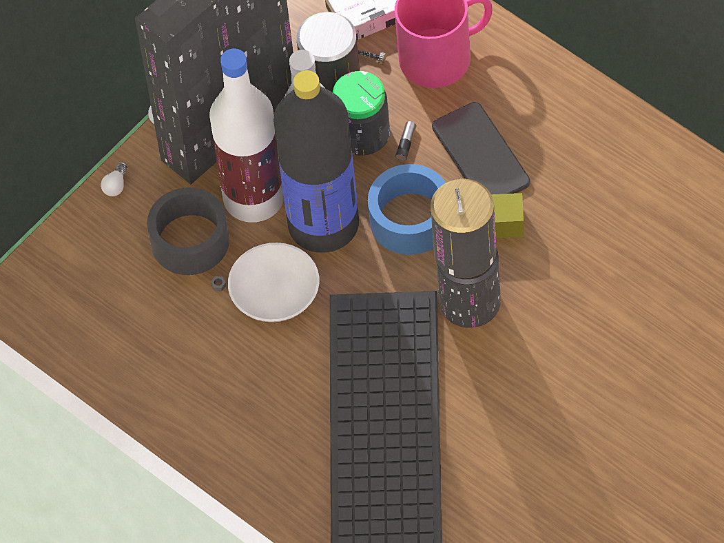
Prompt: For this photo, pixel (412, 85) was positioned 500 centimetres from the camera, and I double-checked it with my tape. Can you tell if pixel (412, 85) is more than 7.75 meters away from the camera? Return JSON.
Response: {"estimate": false}

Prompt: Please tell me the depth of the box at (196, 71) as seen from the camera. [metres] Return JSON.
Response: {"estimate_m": 4.77}

